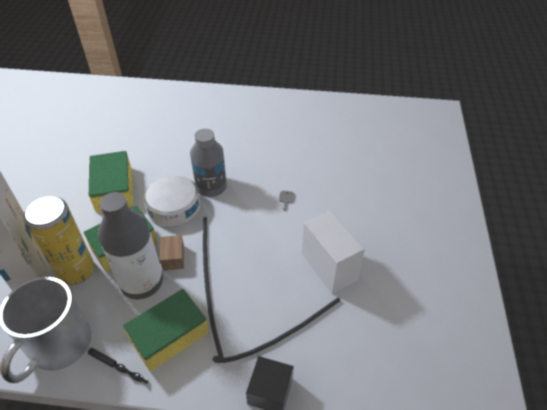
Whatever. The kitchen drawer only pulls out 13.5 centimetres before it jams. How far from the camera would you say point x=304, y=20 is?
253 centimetres
